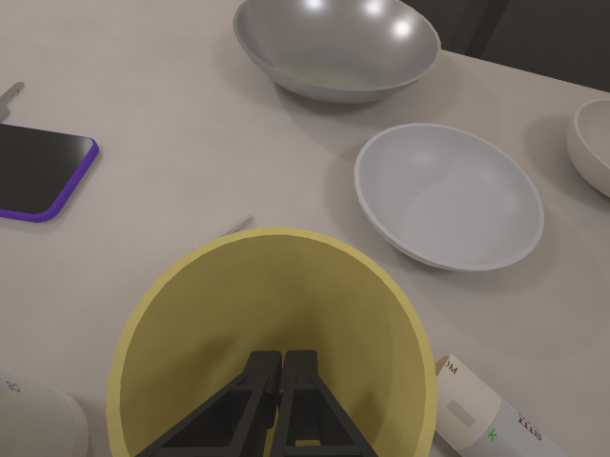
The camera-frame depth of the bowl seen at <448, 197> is 26.7 centimeters.
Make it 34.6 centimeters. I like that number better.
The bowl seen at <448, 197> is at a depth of 26.7 centimeters.
